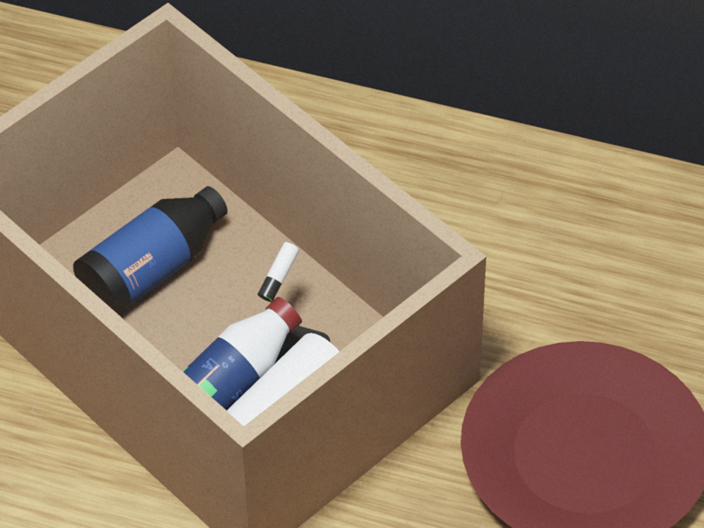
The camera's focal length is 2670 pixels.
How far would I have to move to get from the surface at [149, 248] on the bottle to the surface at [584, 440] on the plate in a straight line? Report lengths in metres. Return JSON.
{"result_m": 0.4}

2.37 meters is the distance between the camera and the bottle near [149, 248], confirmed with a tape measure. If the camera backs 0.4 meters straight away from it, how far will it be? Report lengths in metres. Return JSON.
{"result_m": 2.77}

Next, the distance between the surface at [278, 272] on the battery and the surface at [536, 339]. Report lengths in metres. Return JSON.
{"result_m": 0.24}

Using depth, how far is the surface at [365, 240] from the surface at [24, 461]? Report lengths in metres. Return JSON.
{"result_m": 0.35}

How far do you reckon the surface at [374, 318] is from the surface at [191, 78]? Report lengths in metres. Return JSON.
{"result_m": 0.27}

